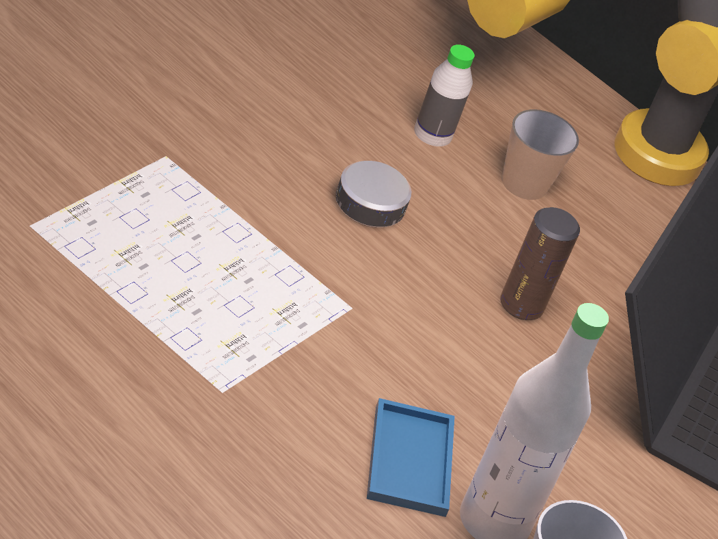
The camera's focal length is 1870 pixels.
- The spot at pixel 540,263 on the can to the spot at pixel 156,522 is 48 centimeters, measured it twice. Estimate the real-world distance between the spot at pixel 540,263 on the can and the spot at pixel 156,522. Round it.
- 48 centimeters
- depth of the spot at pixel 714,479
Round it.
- 178 centimeters
